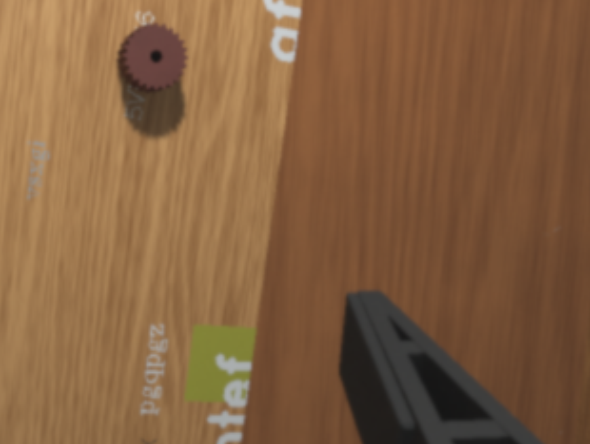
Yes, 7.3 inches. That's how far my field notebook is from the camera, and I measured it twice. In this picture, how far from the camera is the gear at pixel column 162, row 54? Roughly 12.2 inches.
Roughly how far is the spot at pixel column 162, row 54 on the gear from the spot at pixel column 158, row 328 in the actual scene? They're about 5.5 inches apart.
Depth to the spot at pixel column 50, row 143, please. Roughly 12.3 inches from the viewpoint.
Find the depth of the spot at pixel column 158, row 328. 13.6 inches, roughly.
